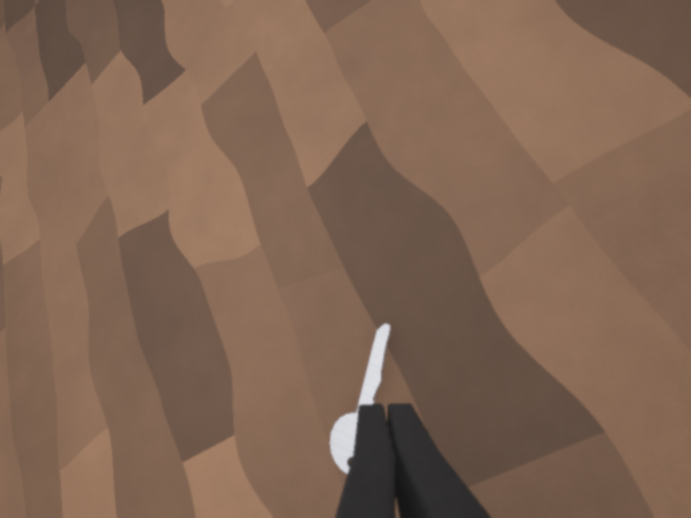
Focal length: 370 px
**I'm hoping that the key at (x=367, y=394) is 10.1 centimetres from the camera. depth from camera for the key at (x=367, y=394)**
I'd say 12.8 centimetres.

